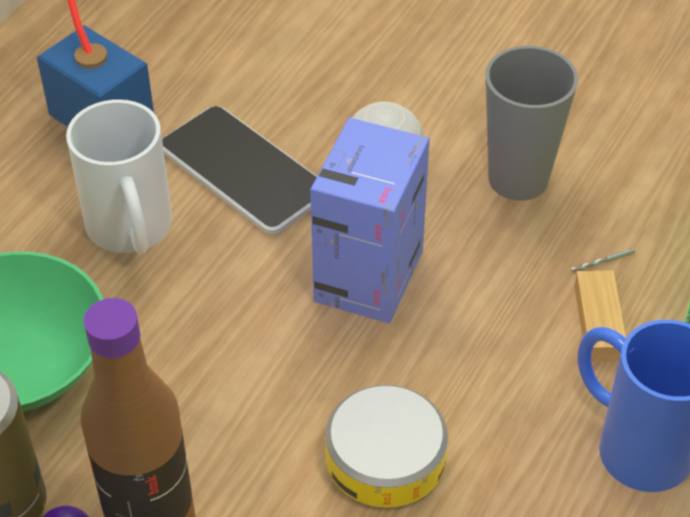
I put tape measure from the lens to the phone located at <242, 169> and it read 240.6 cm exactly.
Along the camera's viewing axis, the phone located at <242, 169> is 240.6 cm out.
